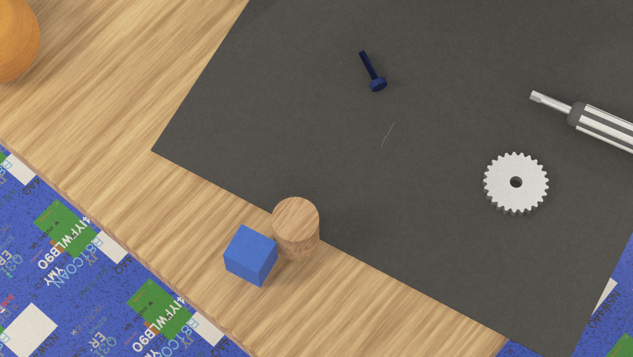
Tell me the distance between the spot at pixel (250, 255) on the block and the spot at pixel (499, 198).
Somewhere around 20.9 cm.

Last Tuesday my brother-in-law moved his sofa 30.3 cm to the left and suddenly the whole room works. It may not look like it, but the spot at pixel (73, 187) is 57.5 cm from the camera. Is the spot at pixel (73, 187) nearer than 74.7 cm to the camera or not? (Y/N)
Y

